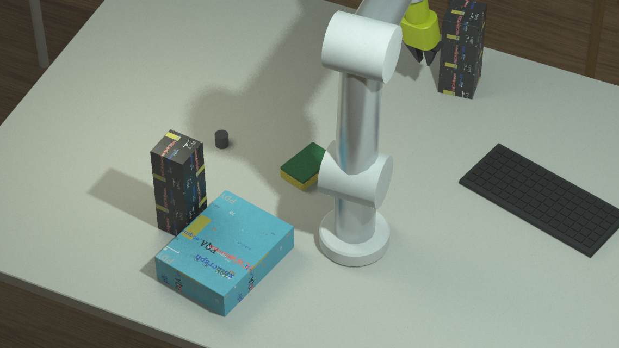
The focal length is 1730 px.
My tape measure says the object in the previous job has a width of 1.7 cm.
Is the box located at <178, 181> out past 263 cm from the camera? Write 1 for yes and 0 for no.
1
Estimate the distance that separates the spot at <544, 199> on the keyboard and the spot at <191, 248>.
About 68 cm
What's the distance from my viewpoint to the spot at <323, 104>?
About 350 cm
